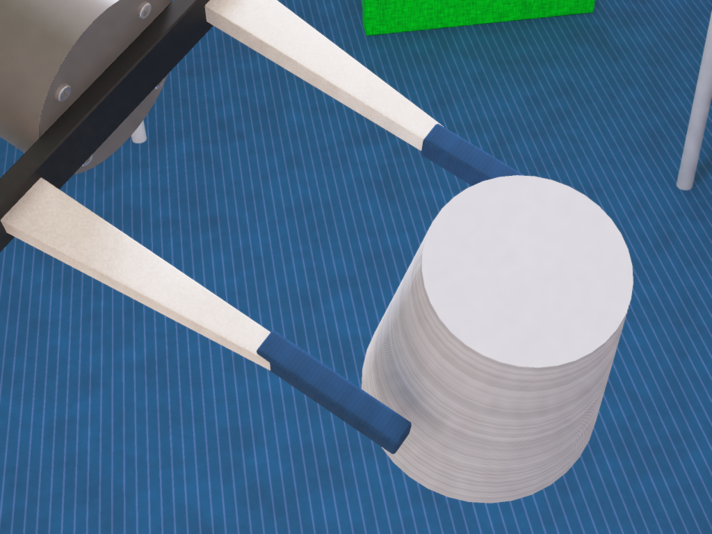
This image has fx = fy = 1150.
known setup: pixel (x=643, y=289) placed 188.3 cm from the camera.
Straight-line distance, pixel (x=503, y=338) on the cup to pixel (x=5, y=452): 152.5 cm.
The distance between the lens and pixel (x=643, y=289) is 188.3 cm.
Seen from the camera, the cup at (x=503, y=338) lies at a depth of 25.9 cm.
